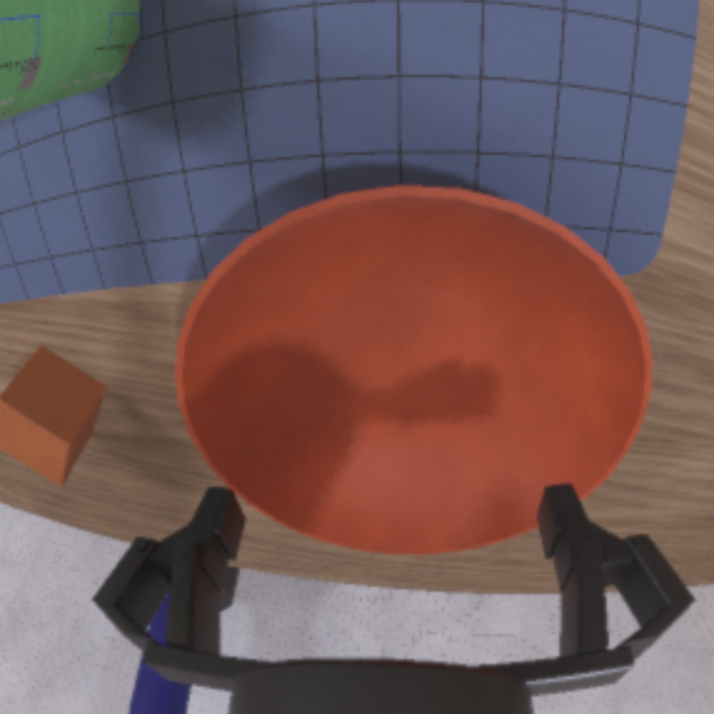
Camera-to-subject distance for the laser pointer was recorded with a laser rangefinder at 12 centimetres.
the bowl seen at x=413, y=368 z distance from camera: 22 centimetres
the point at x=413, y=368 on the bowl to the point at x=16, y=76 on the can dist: 20 centimetres
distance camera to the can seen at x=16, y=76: 9 centimetres
